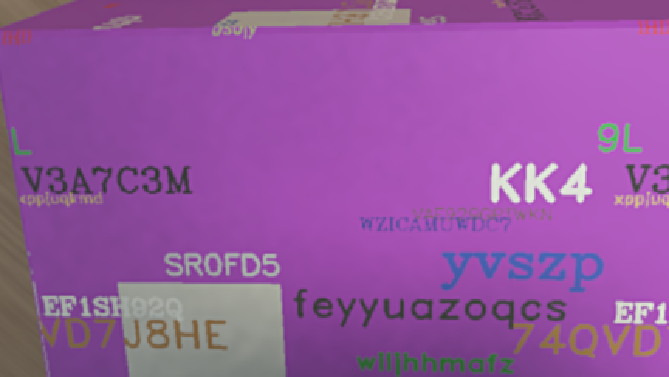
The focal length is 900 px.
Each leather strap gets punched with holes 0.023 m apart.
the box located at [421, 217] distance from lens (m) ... 0.119
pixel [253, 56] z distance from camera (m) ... 0.114
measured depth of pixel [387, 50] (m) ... 0.113
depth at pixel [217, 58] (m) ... 0.115
